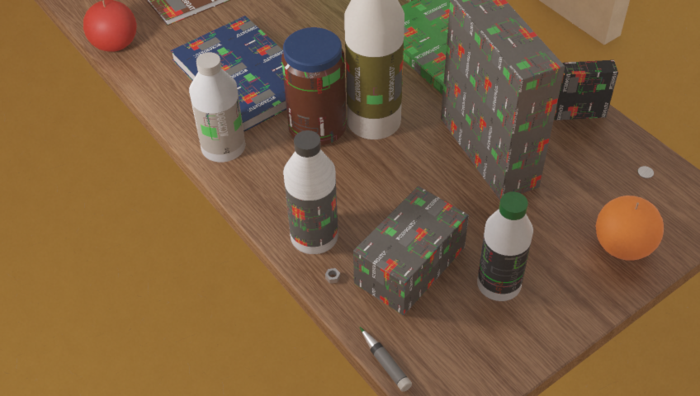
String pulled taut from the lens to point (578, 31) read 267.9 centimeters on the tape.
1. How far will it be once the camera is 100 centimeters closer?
167.9 centimeters.
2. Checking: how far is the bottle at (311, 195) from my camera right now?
100.4 centimeters.
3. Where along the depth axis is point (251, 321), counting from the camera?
205.6 centimeters.
